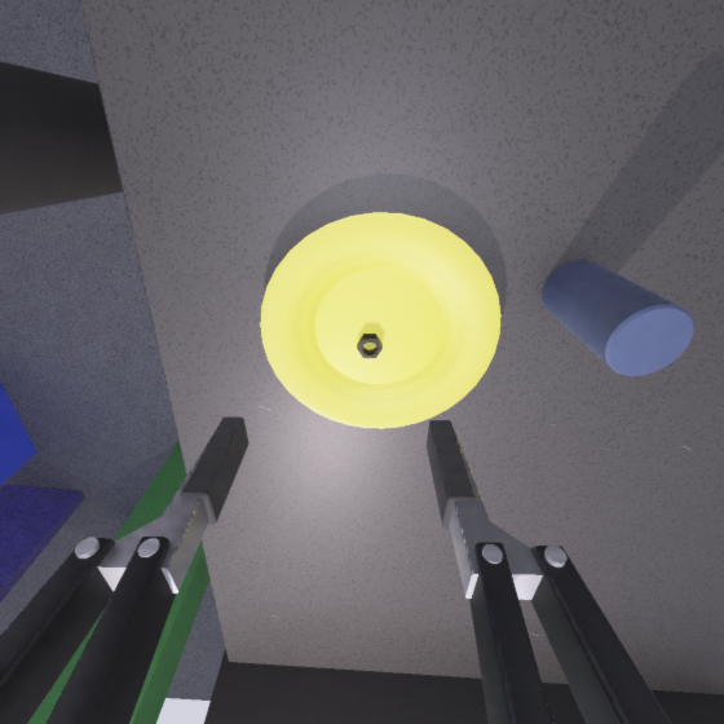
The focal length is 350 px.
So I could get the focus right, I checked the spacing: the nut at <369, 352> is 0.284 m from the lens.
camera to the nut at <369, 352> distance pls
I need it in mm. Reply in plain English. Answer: The z-distance from the camera to the nut at <369, 352> is 284mm.
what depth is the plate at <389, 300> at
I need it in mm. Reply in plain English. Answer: Along the camera's viewing axis, the plate at <389, 300> is 265mm out.
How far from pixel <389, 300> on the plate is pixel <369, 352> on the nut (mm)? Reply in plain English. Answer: The vector from pixel <369, 352> on the nut to pixel <389, 300> on the plate has a length of 45mm.
